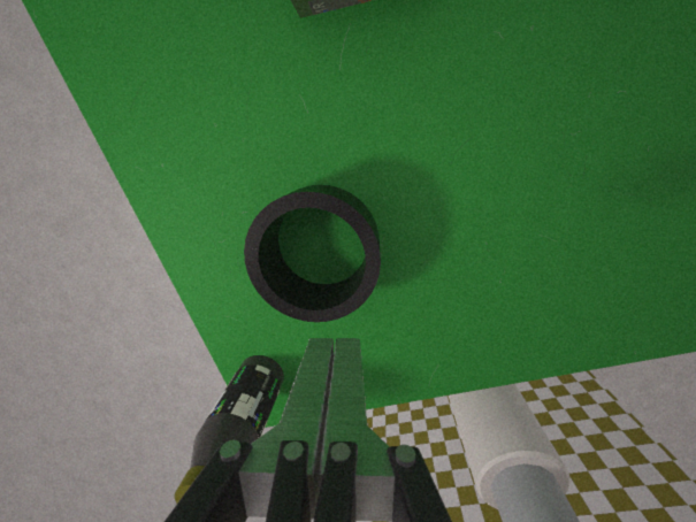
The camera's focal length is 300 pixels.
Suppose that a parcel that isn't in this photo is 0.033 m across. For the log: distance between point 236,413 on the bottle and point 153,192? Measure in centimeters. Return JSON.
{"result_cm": 19.3}
